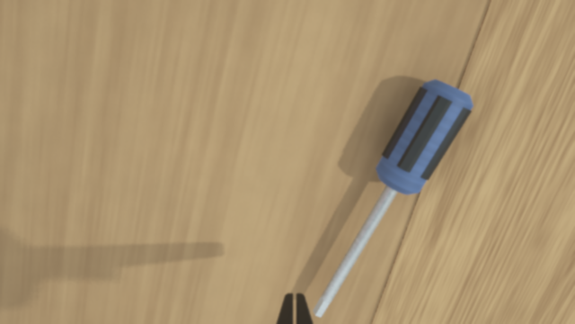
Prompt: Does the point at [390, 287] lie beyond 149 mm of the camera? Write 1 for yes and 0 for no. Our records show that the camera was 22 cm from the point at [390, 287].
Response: 1.

